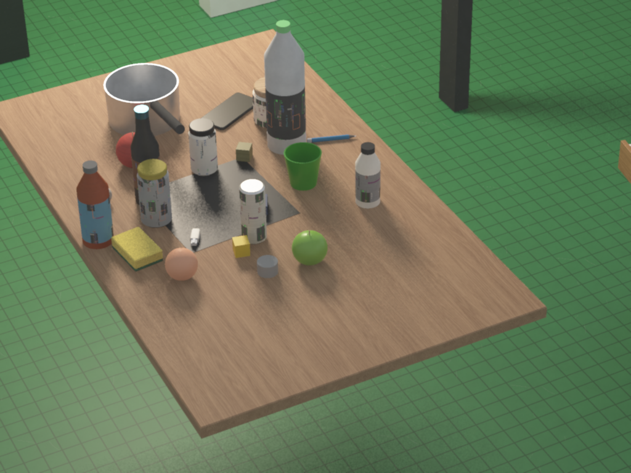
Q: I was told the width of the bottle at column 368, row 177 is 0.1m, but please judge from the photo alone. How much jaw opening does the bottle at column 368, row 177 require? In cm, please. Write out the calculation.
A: Distance ≈ 372.8 cm
Opposite edges: (355, 175), (379, 175)
Size in the image = 379 - 355 = 24 px
Focal length ≈ 1760 px
True size = distance * size in the image / focal length = 372.8 * 24 / 1760 = 5.1 cm
